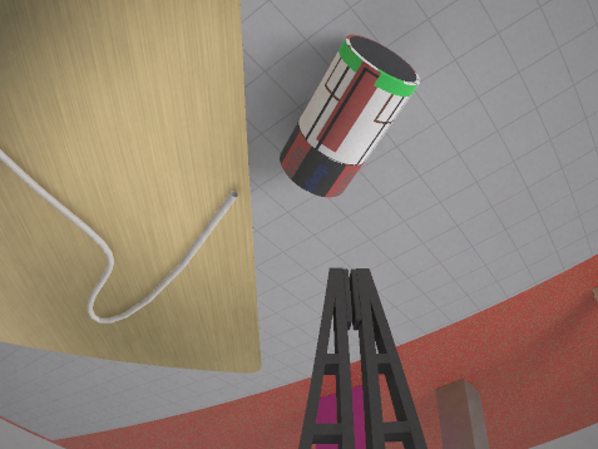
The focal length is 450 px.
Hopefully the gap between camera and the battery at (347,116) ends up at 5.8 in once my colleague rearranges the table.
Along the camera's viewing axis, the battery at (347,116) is 6.4 in out.
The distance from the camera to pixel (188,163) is 8.6 in.
